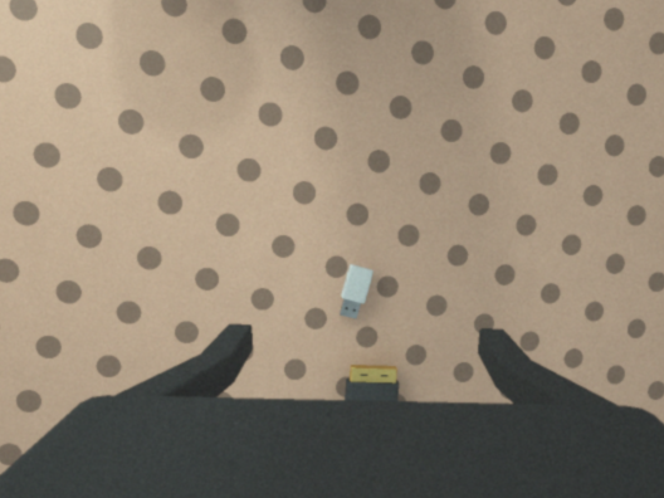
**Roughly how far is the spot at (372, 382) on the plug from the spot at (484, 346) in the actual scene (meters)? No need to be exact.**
0.16 m

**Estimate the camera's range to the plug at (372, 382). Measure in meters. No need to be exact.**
0.31 m

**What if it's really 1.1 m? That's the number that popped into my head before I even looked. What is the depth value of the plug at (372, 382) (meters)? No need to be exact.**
0.31 m

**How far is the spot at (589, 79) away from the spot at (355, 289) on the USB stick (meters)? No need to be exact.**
0.22 m

